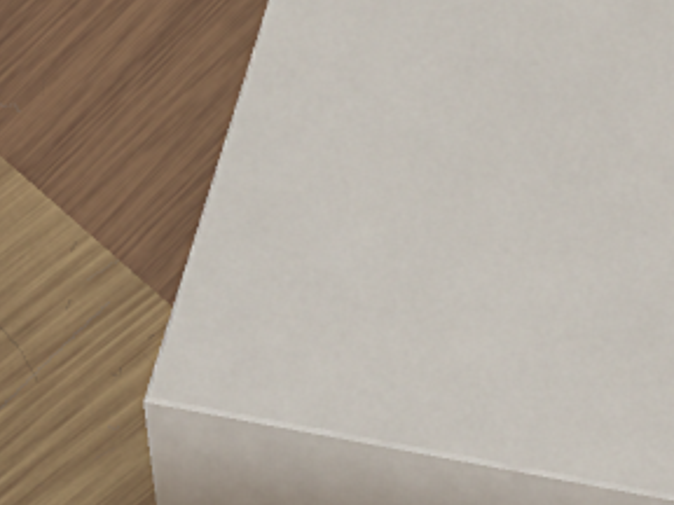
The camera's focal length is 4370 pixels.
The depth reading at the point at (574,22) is 84.2 centimetres.
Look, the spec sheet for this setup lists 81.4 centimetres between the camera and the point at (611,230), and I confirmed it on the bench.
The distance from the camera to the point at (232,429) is 79.7 centimetres.
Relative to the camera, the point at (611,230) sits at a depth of 81.4 centimetres.
